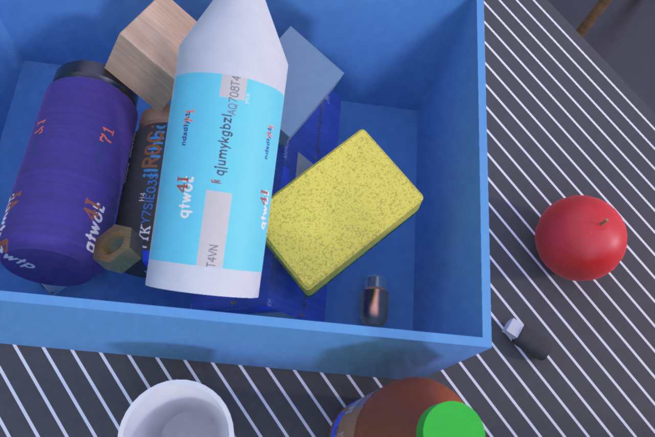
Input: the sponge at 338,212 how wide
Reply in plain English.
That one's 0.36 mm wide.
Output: 0.36 mm can't be right. It looks like about 69 mm.
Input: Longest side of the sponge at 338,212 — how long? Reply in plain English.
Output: Roughly 101 mm.
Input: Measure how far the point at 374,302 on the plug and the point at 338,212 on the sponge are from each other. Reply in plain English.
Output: Estimated: 122 mm.
